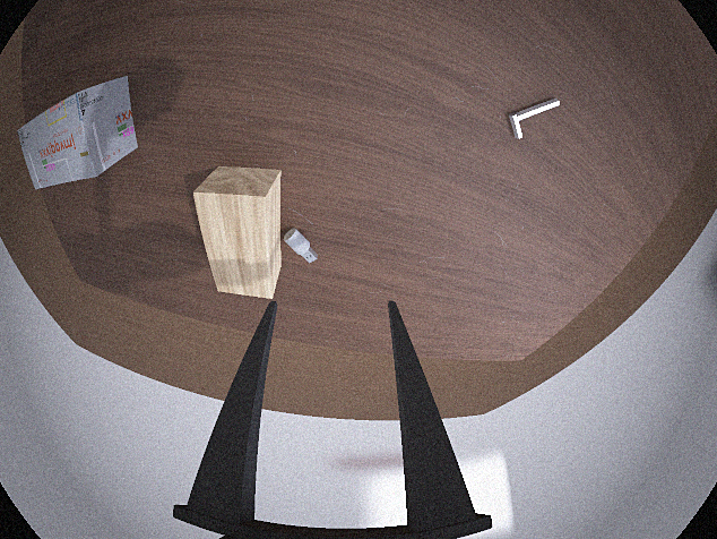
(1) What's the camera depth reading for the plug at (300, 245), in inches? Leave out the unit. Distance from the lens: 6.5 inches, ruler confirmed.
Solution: 6.5
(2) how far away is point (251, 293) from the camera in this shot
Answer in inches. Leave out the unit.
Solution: 6.5
